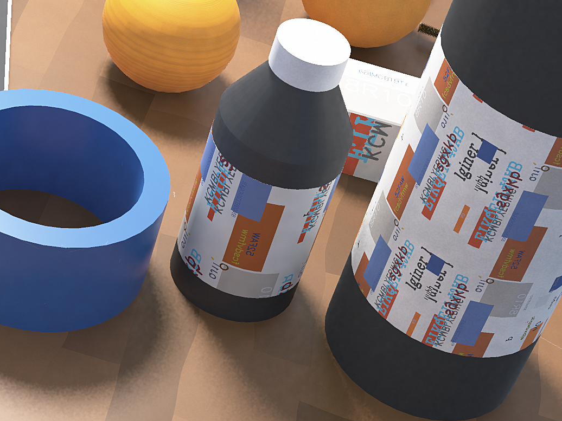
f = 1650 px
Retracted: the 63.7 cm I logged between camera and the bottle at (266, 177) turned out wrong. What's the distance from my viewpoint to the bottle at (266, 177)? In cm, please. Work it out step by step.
Physical span: about 5.5 cm
Edges: (205, 148), (333, 191)
Apparent span = sqrt((333 - 205)^2 + (191 - 148)^2) = 135 px
Distance = focal length * physical span / apparent span = 1650 * 5.5 / 135 = 67.2 cm
